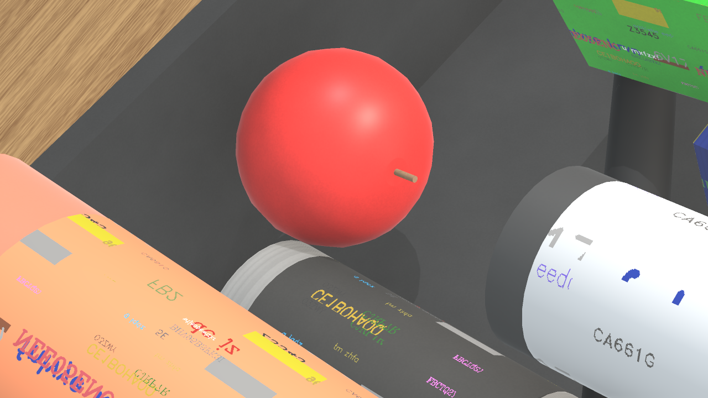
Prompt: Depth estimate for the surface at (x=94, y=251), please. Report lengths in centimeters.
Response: The surface at (x=94, y=251) sits about 48.6 centimetres away.

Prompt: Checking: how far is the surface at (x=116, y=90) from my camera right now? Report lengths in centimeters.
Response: Roughly 61.8 centimetres.

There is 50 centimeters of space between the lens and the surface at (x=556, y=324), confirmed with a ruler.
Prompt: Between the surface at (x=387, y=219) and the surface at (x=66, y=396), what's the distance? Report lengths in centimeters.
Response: 20.3 centimetres

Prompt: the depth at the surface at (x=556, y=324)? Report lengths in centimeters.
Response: The answer is 50 centimetres.

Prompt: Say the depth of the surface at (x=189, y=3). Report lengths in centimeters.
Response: Depth: 184.4 centimetres.

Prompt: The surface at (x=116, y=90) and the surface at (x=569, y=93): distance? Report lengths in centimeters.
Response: Straight line: 20.7 centimetres.

